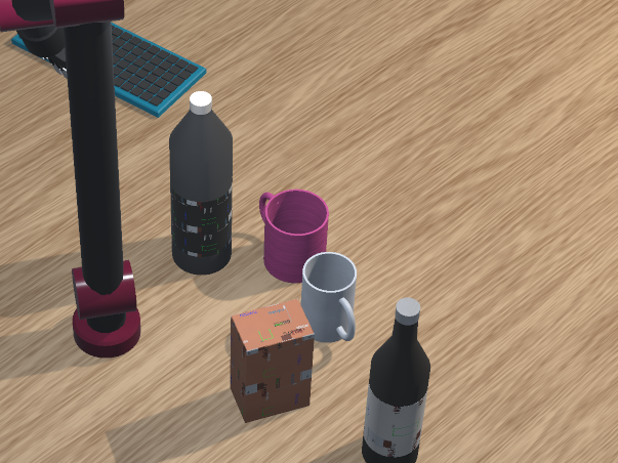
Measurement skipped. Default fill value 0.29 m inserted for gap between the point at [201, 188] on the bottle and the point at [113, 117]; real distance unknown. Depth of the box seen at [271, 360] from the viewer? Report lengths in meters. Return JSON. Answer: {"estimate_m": 2.31}
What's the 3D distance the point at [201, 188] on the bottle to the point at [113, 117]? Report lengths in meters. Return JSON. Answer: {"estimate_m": 0.31}
